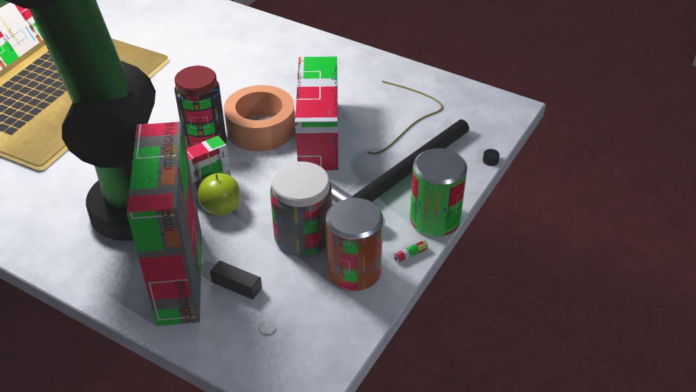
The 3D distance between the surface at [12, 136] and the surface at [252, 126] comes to 0.39 m.
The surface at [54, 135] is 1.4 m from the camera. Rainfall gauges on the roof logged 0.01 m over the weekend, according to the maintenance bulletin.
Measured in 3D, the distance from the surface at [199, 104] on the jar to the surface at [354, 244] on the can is 0.38 m.
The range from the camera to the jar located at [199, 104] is 1.3 m.
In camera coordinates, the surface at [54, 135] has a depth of 1.4 m.
